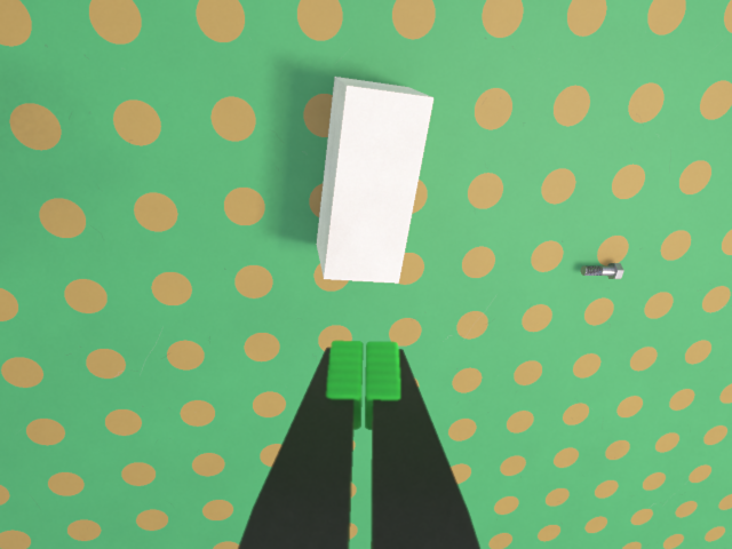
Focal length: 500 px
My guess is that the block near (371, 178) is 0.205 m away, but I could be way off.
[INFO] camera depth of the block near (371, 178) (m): 0.21
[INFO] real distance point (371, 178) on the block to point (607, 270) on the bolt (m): 0.167
